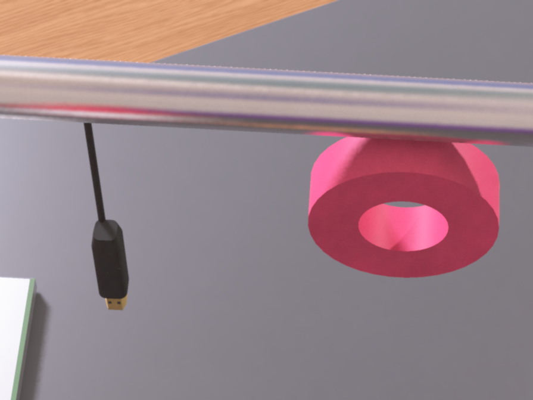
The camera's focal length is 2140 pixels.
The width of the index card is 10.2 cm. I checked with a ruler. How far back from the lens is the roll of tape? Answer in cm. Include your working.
True size ≈ 6.7 cm
Opposite edges: (309, 203), (498, 213)
Apparent size = √((498 − 309)² + (213 − 203)²) = 189 px
Distance = focal length × true size ÷ apparent size = 2140 × 6.7 ÷ 189 = 75.9 cm
